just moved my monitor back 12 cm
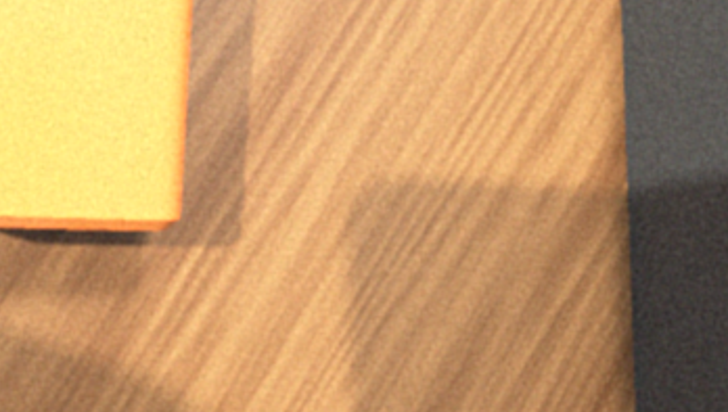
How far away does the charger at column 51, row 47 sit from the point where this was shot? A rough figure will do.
9 cm.
